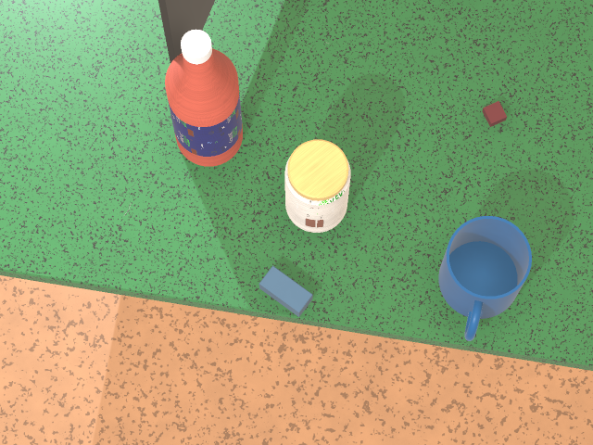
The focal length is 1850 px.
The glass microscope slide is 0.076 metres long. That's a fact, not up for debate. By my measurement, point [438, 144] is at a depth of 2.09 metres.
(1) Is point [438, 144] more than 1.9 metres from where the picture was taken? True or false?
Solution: True.
